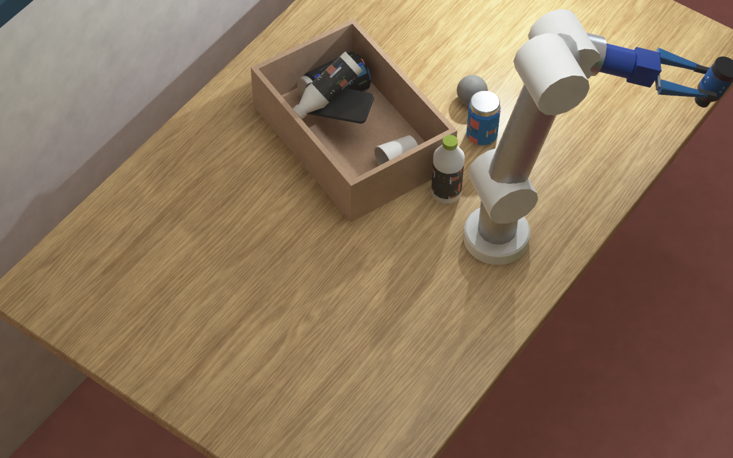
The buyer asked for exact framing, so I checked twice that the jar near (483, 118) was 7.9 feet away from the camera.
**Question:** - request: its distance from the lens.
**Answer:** 7.9 feet

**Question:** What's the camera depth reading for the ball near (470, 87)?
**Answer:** roughly 8.1 feet

